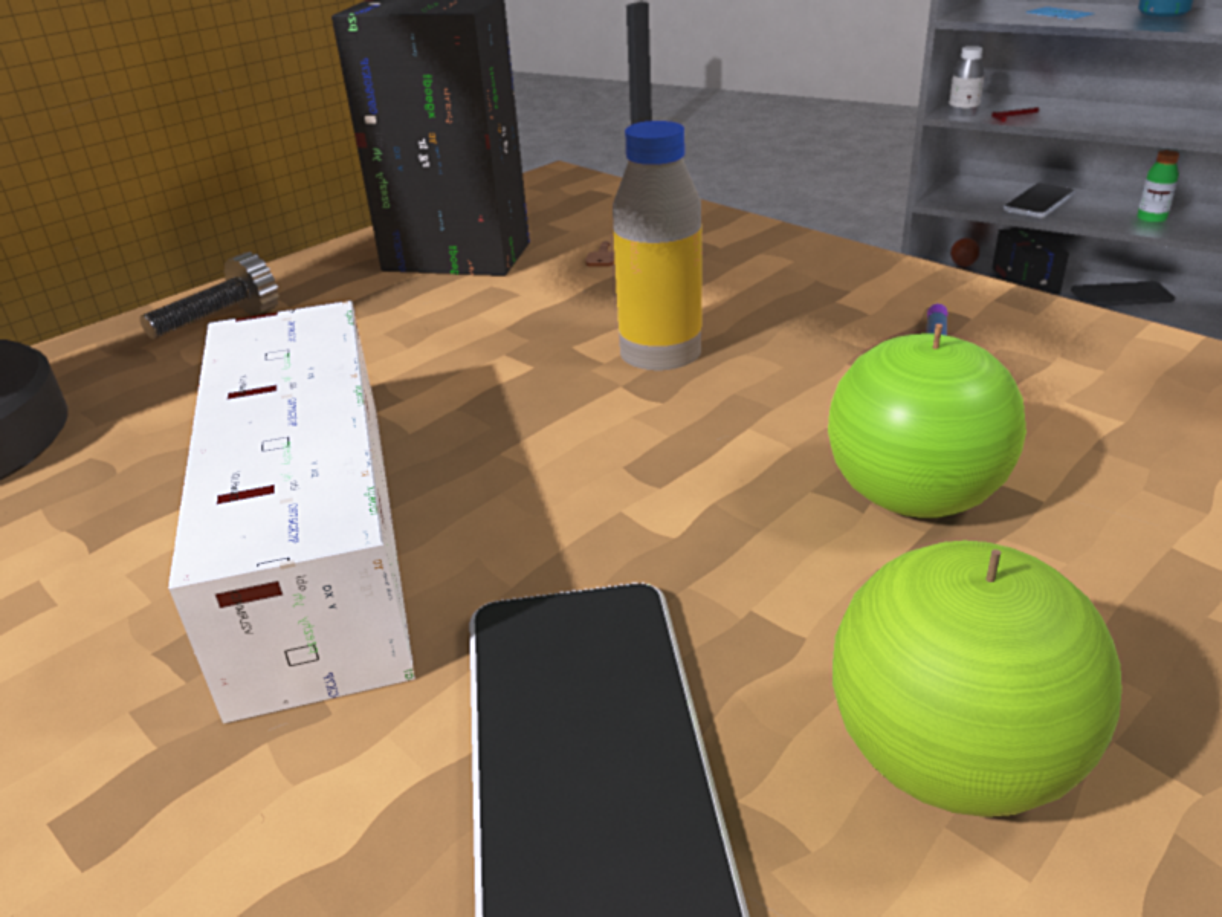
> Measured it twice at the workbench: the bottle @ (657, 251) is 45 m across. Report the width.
Roughly 45 mm. The 45 m figure must have the wrong number or unit.
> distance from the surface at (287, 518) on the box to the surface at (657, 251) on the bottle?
250 mm.
